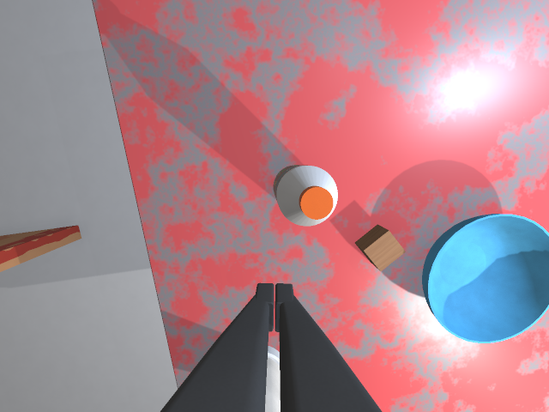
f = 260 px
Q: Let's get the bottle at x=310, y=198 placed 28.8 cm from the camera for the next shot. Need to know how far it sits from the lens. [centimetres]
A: Approximately 24 cm.
